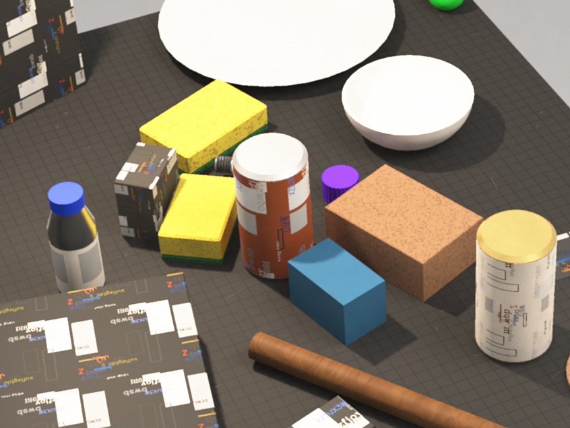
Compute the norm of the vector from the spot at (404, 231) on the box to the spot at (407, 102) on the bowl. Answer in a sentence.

A straight line from the spot at (404, 231) on the box to the spot at (407, 102) on the bowl would be 0.8 feet long.

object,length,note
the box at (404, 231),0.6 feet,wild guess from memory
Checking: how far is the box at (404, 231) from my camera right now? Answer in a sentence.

The camera sees the box at (404, 231) at a depth of 5.4 feet.

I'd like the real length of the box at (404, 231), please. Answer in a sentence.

Along its longest axis, the box at (404, 231) measures 0.4 feet.

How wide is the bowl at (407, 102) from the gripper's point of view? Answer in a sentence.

The bowl at (407, 102) has a width of 0.4 feet.

